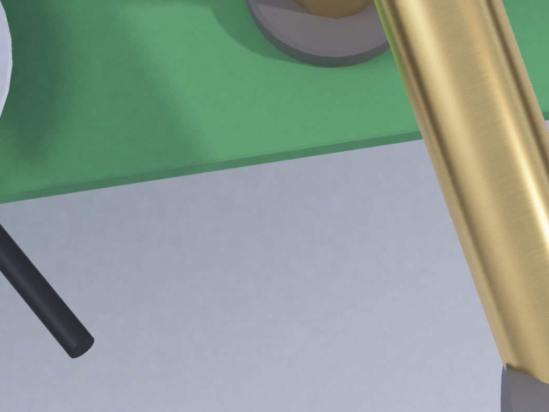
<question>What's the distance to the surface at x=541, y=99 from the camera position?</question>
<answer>2.1 meters.</answer>
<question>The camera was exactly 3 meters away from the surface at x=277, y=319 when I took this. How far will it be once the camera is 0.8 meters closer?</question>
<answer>2.2 meters.</answer>
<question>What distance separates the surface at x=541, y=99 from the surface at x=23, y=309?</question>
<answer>1 meter.</answer>
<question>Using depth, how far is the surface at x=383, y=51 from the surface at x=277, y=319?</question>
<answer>0.8 meters.</answer>
